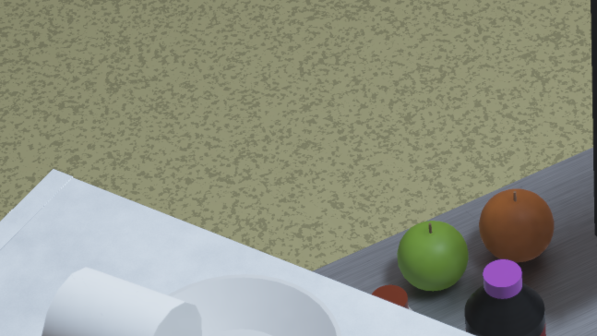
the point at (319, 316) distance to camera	1.38 m
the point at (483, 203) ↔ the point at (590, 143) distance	1.45 m
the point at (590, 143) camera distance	3.36 m
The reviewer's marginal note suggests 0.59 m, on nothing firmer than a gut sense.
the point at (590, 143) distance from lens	3.36 m
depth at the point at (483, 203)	1.94 m
